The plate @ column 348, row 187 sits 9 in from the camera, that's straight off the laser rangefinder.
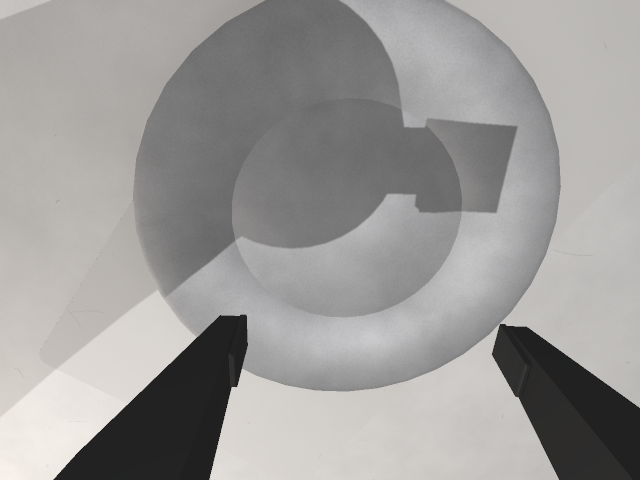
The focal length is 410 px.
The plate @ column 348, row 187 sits 9 in from the camera.
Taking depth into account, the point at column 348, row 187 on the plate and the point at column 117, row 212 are 5 in apart.
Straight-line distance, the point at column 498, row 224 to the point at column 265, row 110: 6 in.
